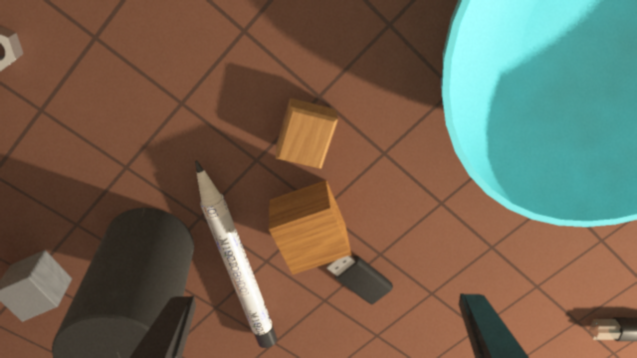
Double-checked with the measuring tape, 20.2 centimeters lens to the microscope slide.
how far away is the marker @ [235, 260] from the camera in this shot 28.6 centimeters
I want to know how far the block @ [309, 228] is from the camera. 26 centimeters
